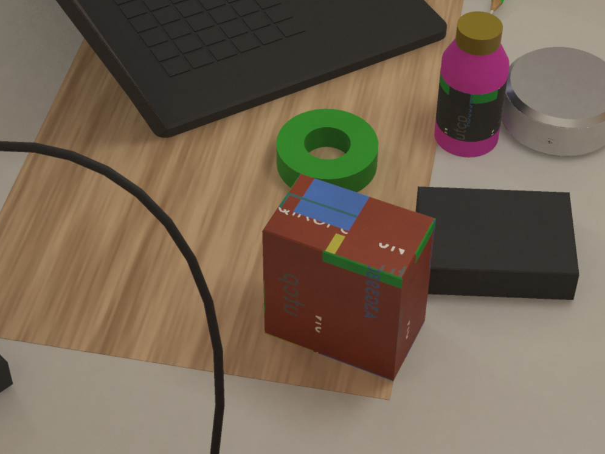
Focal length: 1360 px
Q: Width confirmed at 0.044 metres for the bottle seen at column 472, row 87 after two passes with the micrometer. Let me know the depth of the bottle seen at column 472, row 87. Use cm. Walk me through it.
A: Physical span ~ 4.4 cm, as given
Edge pixels: (440, 79), (505, 88)
Span in the image = sqrt((505 - 440)**2 + (88 - 79)**2) = 66 px
Distance from the camera = focal length * physical span / span in the image = 1360 * 4.4 / 66 = 90.7 cm
